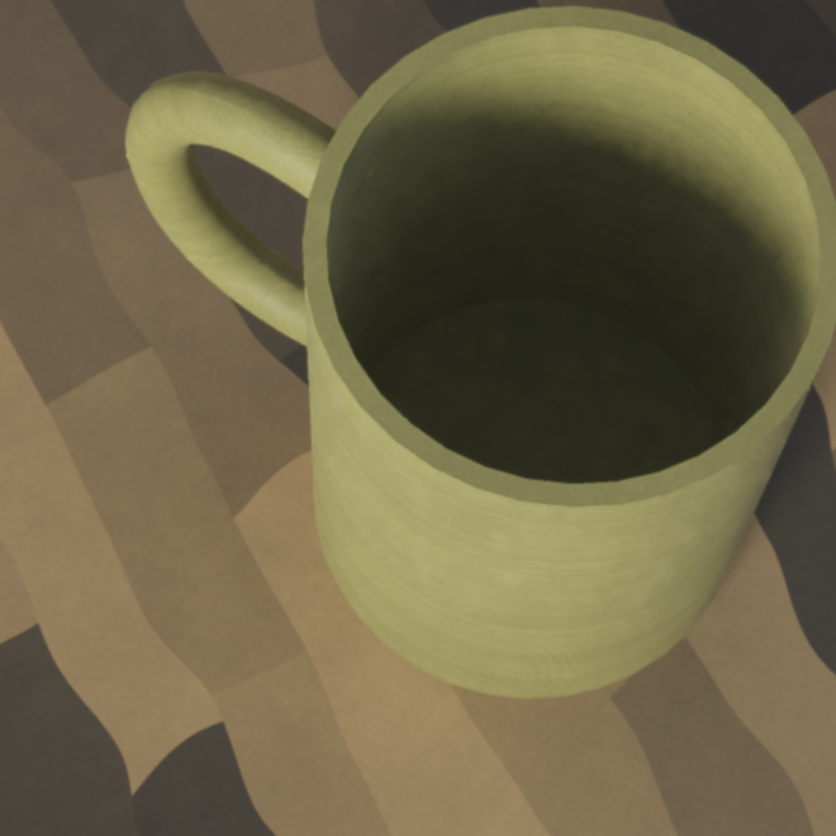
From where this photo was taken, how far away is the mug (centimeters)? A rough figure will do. 45
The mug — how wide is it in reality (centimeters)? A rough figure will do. 8
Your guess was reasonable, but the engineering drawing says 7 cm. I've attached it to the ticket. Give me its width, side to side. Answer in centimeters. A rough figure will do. 7
